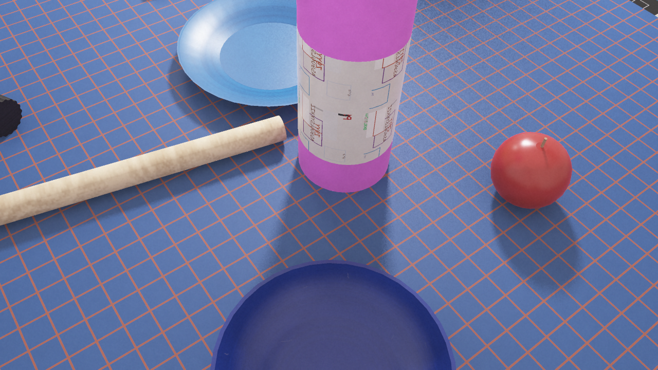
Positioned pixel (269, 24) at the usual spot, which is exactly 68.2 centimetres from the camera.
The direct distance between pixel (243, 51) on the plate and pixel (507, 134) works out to 30 centimetres.
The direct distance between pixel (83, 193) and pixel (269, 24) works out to 29.9 centimetres.
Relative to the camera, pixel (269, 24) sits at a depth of 68.2 centimetres.
